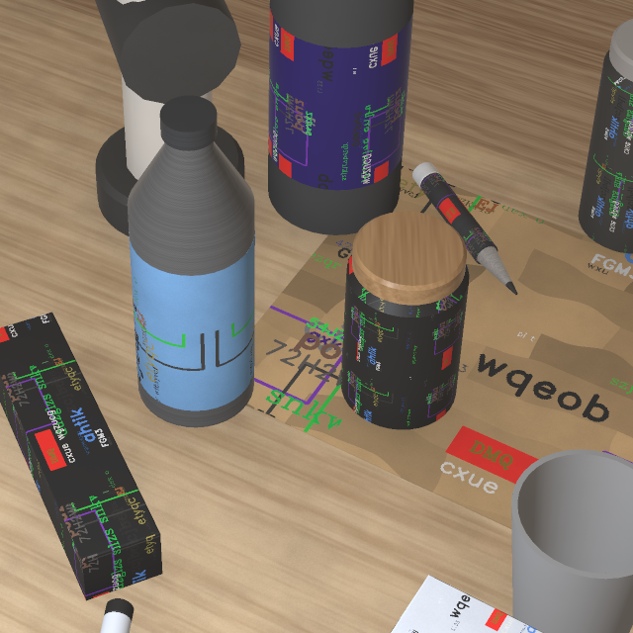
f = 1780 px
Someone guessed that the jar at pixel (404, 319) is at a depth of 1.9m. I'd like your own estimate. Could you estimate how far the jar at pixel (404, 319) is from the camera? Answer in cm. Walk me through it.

Physical size: about 13.0 cm
Edges: (399, 429), (411, 212)
Size in the image = sqrt((411 - 399)^2 + (429 - 212)^2) = 217 px
Distance = focal length * physical size / size in the image = 1780 * 13.0 / 217 = 106.6 cm
